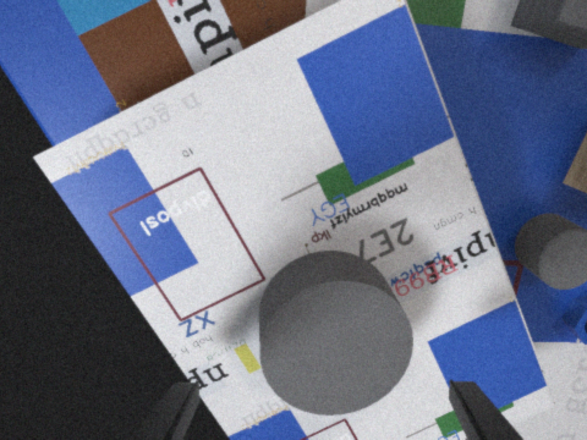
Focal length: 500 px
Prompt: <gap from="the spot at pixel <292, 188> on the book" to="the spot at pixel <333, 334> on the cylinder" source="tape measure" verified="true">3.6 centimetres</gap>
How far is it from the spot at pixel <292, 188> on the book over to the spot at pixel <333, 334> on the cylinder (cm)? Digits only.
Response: 3.6

